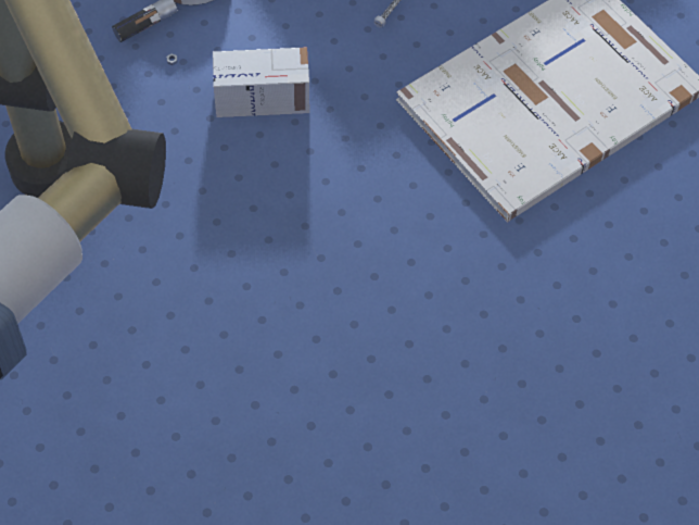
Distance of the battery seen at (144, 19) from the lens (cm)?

145.9 centimeters

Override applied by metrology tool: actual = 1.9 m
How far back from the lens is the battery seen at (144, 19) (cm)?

190 centimeters

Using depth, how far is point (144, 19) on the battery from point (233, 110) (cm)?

18 centimeters

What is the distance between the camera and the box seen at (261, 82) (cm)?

180 centimeters

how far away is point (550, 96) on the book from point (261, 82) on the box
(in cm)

35.9 centimeters

